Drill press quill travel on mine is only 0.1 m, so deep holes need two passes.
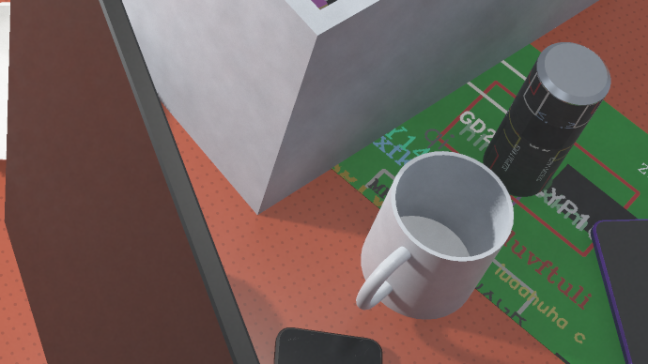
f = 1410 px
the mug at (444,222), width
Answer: approximately 0.081 m
